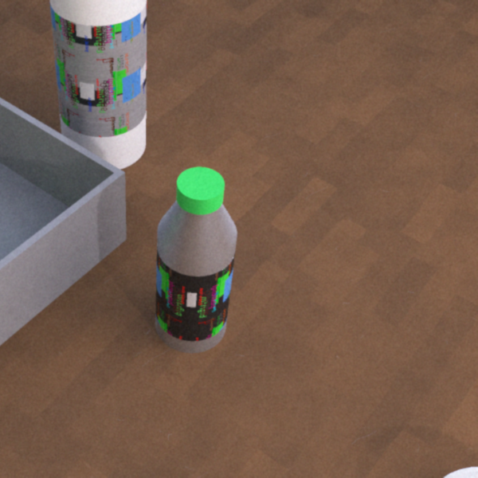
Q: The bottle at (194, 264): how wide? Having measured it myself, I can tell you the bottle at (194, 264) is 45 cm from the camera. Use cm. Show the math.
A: Distance from the camera ≈ 45.0 cm (your figure)
Edges: (157, 256), (233, 263)
Apparent size = √((233 - 157)² + (263 - 256)²) = 76 px
Focal length ≈ 850 px
Physical size = distance from the camera × apparent size / focal length = 45.0 × 76 / 850 = 4.0 cm
